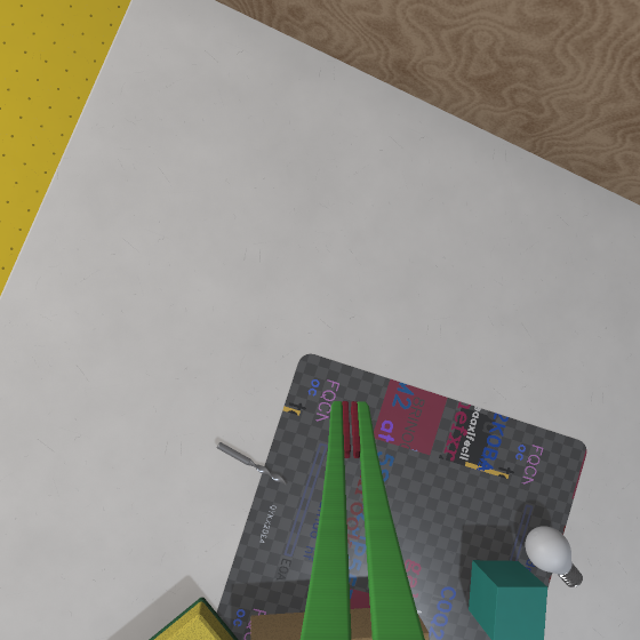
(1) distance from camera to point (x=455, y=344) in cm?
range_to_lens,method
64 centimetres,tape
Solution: 64 centimetres
